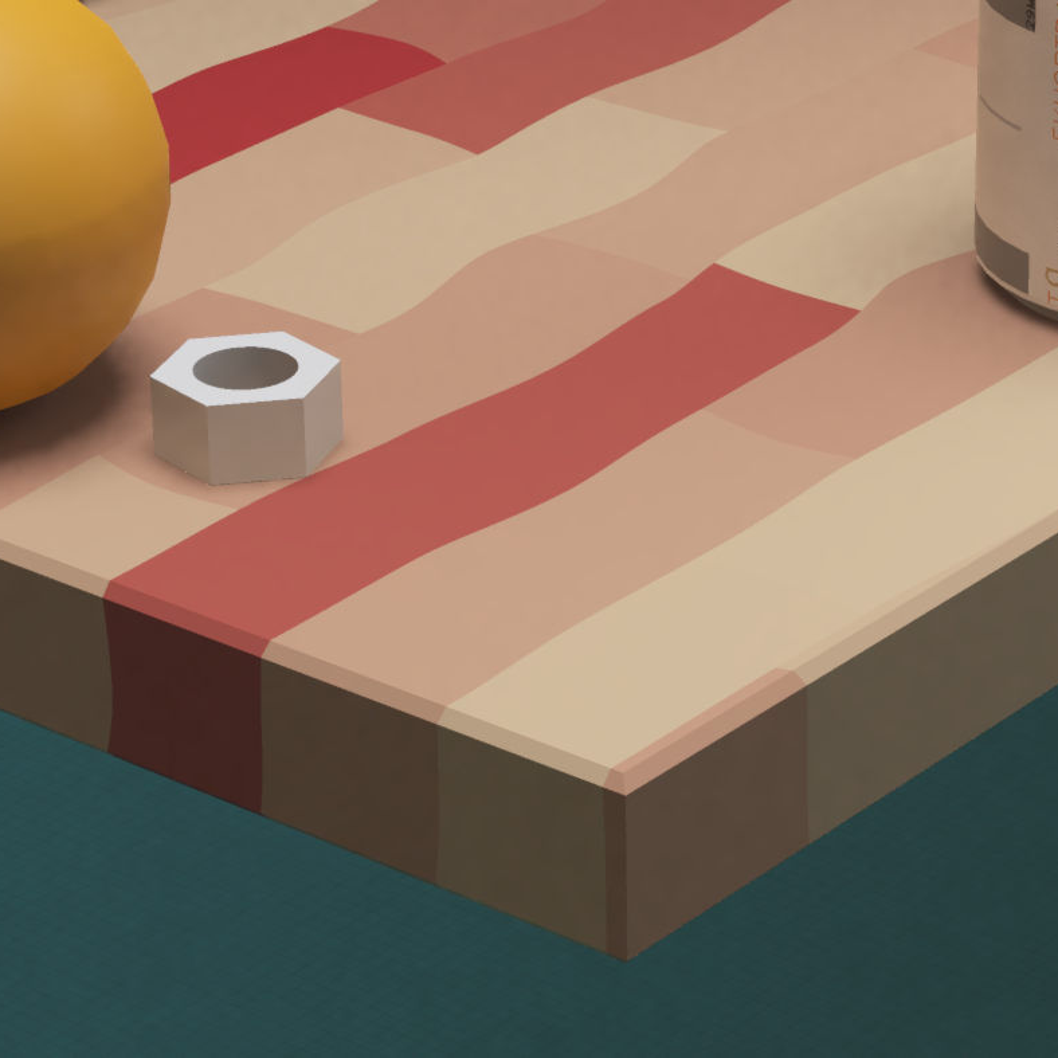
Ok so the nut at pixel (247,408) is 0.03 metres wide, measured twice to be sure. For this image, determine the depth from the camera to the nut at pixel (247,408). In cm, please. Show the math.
Physical size ≈ 3.0 cm (as stated)
Edges: (152, 416), (341, 400)
Size in pixels = √((341 - 152)² + (416 - 400)²) = 190 px
Focal length ≈ 5220 px
Distance = focal length · physical size / size in pixels = 5220 · 3.0 / 190 = 82.4 cm
